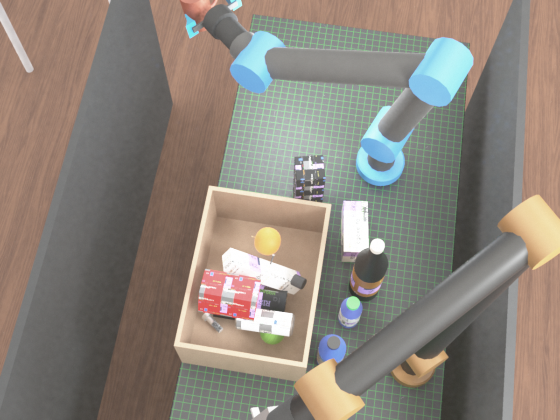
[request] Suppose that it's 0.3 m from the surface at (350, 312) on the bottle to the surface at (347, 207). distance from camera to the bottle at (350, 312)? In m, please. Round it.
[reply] 2
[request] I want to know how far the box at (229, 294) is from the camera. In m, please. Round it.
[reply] 1.9
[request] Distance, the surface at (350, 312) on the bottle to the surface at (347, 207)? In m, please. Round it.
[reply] 0.3
